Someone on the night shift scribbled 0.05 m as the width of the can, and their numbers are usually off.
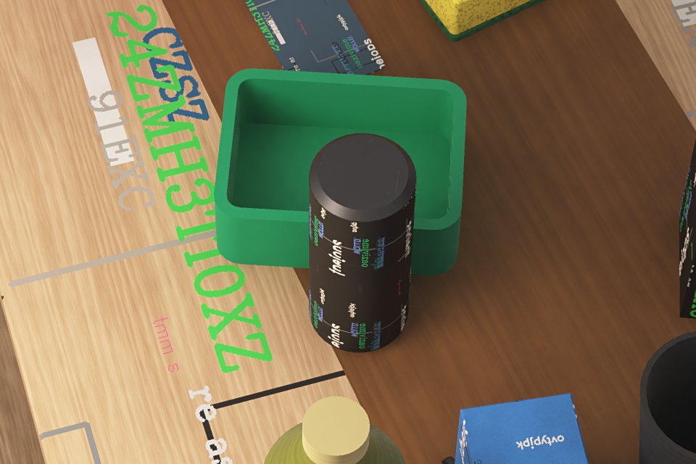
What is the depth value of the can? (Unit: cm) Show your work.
True size: about 5.2 cm
Edge pixels: (309, 242), (412, 242)
Apparent size = 412 - 309 = 103 px
Focal length: about 2500 px
Depth = focal length * true size / apparent size = 2500 * 5.2 / 103 = 126.2 cm
